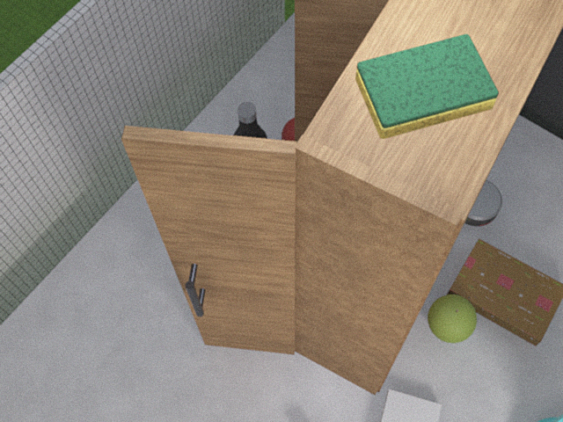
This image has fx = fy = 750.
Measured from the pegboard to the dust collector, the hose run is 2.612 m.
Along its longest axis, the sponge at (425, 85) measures 0.109 m.
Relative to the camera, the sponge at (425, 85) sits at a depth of 0.643 m.
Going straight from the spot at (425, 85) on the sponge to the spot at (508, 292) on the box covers 0.723 m.
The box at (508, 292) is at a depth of 1.271 m.
